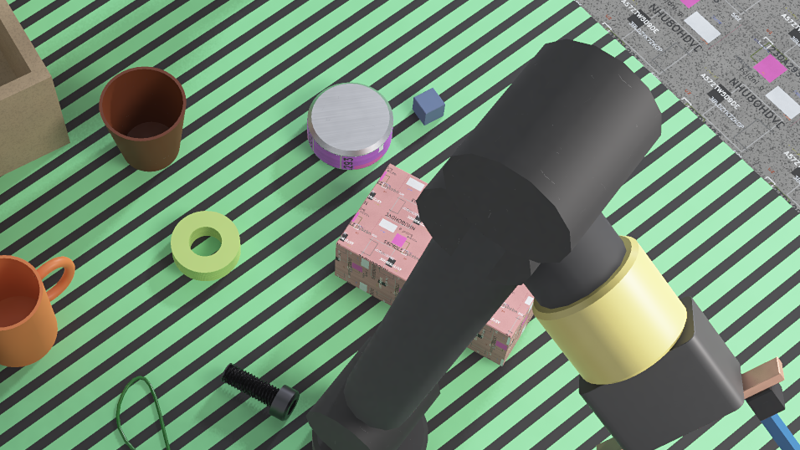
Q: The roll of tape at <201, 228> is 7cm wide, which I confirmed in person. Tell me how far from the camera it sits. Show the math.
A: Physical span = 7.0 cm (your figure)
Edges: (171, 245), (239, 245)
Apparent span = 239 - 171 = 68 px
Focal length ≈ 1500 px
Depth = focal length · physical span / apparent span = 1500 · 7.0 / 68 = 154.4 cm
